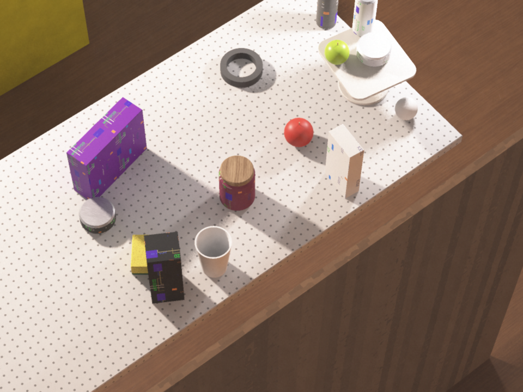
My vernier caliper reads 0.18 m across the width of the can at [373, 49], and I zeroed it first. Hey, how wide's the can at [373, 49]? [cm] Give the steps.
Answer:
Physical size = 18.0 cm, as given
Answer: 18.0 cm
